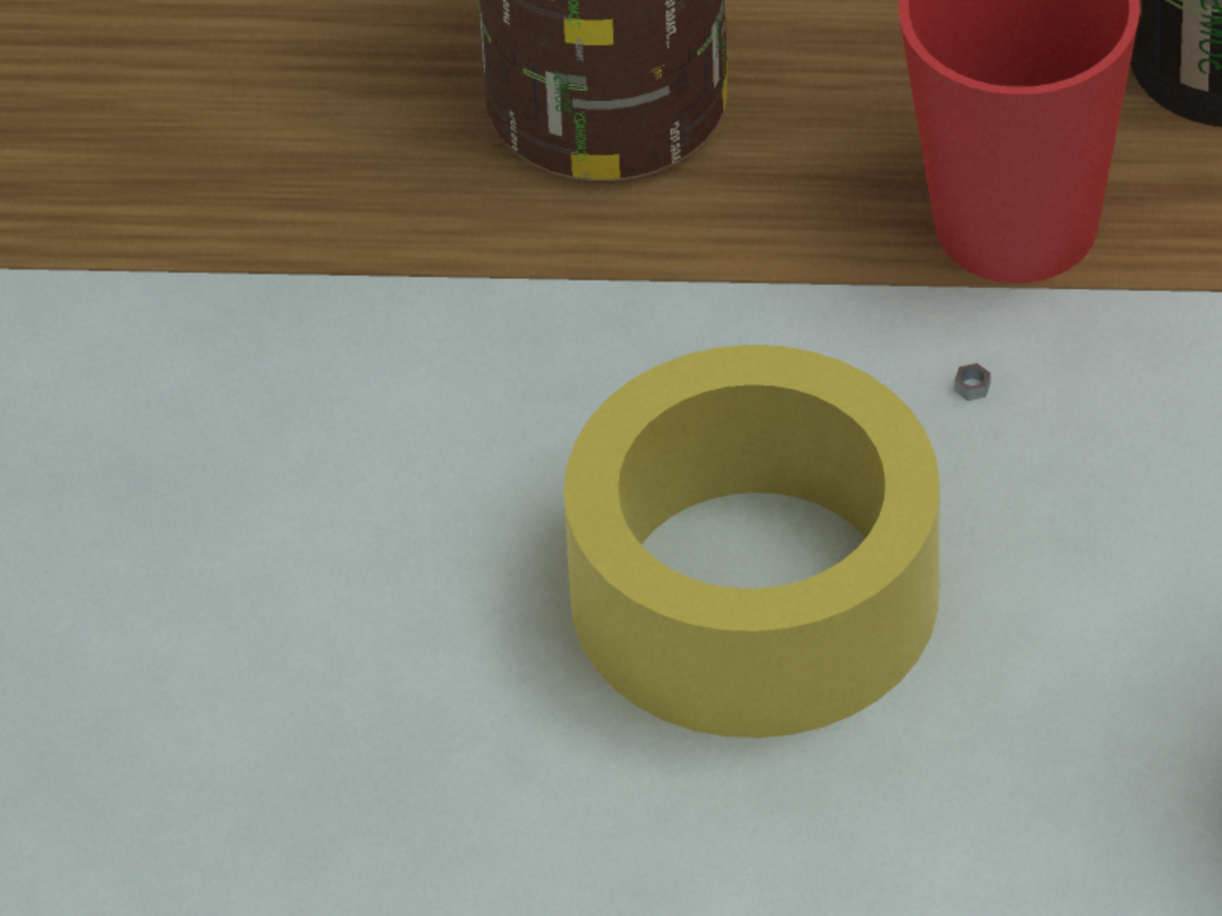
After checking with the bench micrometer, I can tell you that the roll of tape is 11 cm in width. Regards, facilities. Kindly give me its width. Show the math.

True size ≈ 11.0 cm, as given
So the width is 11.0 cm.
